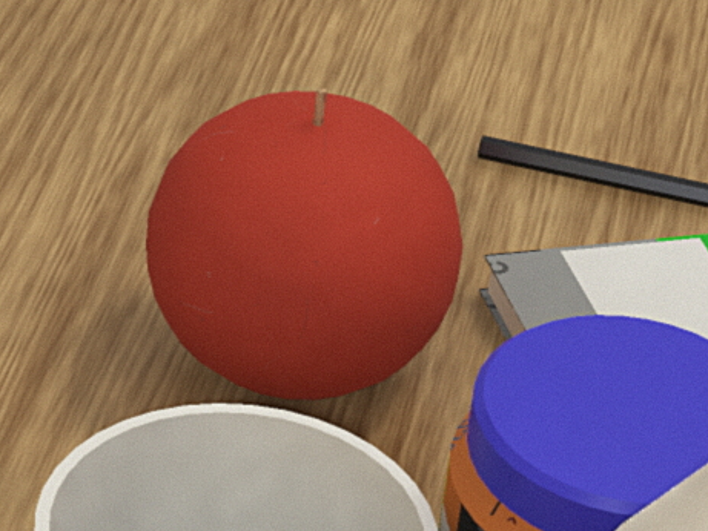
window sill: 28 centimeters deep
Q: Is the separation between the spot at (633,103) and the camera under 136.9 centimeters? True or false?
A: true
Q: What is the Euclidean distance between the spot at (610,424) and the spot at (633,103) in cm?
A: approximately 31.7 centimeters
